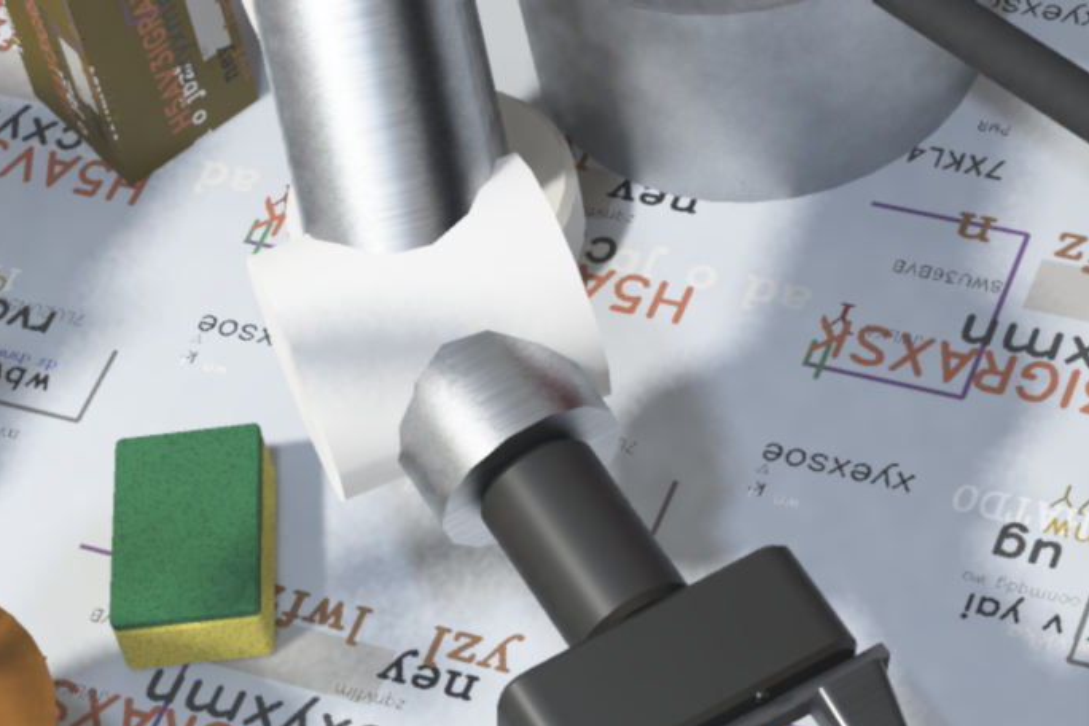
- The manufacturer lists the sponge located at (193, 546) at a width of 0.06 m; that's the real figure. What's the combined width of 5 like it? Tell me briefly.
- It works out to 0.3 m.
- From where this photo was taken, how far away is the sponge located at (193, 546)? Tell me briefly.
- The depth of the sponge located at (193, 546) is 1.4 m.
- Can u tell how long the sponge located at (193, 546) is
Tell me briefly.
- Along its longest axis, the sponge located at (193, 546) measures 0.09 m.
